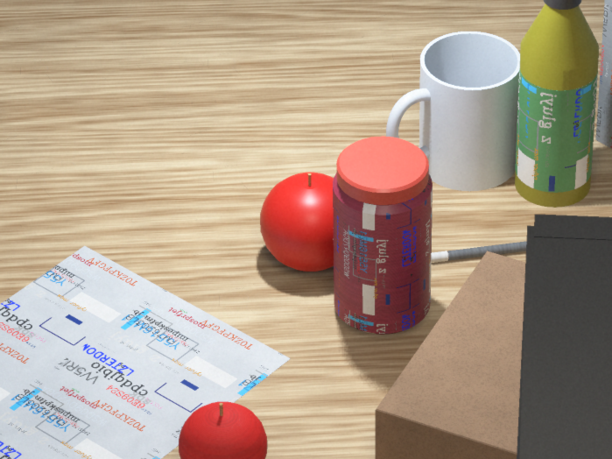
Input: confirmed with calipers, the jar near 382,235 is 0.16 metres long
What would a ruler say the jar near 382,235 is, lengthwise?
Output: Along its longest axis, the jar near 382,235 measures 0.16 metres.
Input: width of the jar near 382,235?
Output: The width across the jar near 382,235 works out to 0.08 metres.
